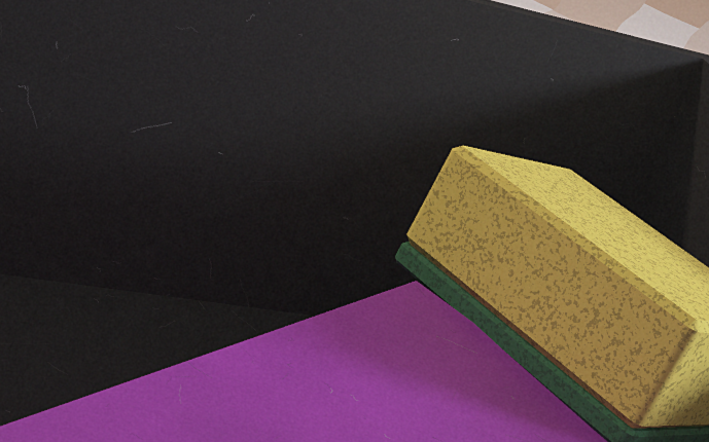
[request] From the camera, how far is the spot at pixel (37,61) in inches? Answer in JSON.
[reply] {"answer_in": 15.9}
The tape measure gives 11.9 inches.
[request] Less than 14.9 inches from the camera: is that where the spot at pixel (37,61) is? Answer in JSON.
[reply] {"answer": true}
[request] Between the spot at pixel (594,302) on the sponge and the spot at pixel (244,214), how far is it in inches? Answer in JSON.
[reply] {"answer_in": 4.2}
